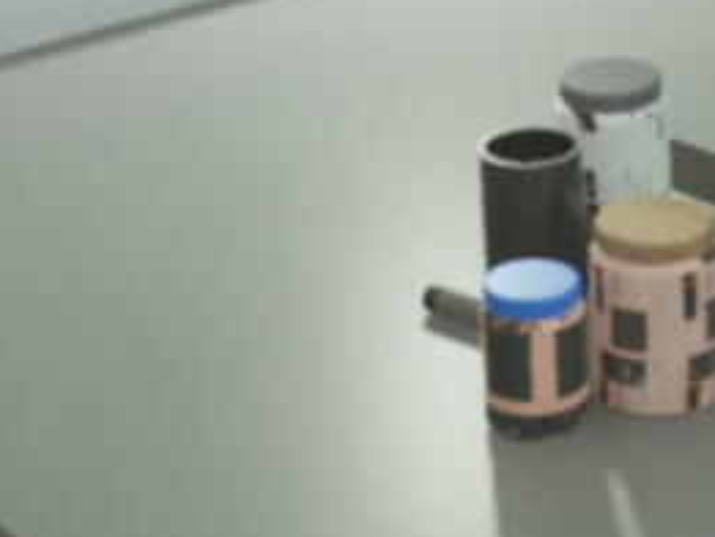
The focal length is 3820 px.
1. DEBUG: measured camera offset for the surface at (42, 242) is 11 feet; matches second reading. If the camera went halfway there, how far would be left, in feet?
5.5
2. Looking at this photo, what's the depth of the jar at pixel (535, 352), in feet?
9.5
